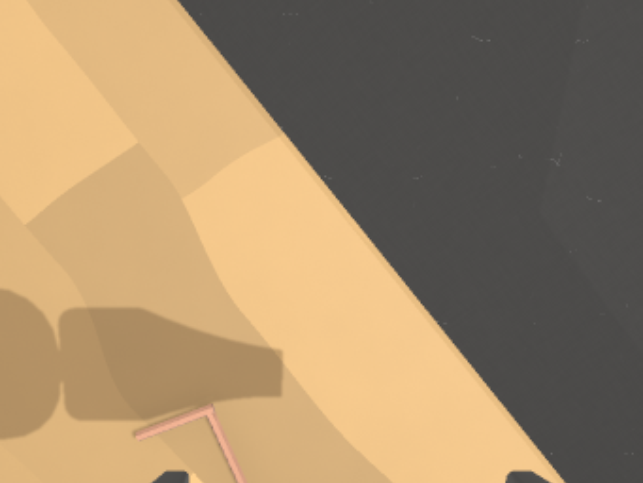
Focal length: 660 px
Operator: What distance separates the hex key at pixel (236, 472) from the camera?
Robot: The camera is 8.6 inches from the hex key at pixel (236, 472).
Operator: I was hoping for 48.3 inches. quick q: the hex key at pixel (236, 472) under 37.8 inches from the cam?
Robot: Yes
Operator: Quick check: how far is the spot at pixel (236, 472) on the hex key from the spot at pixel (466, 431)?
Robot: That's roughly 3.1 inches.
